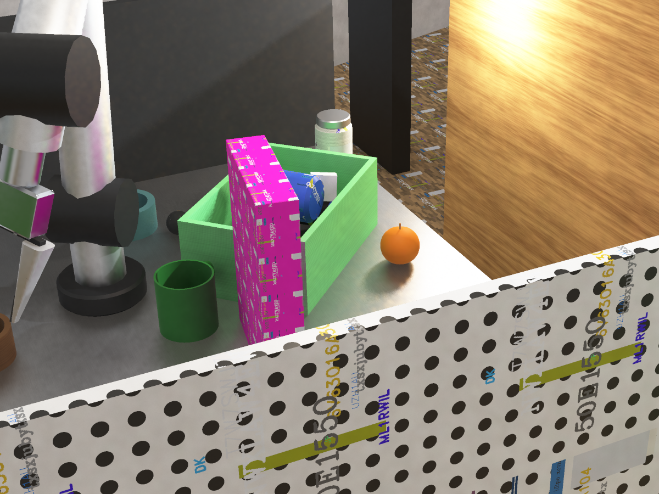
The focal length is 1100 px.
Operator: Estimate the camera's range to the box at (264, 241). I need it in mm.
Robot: 1296 mm
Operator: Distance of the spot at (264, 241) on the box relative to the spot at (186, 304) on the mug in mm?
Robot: 248 mm
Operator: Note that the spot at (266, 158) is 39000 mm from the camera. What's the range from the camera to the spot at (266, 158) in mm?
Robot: Roughly 1385 mm. The 39000 mm figure must have the wrong number or unit.
